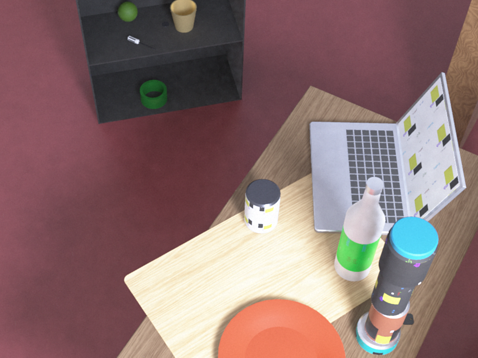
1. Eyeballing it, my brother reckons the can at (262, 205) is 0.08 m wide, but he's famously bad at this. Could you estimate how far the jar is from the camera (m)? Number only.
1.27
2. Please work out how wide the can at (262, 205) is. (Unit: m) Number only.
0.07
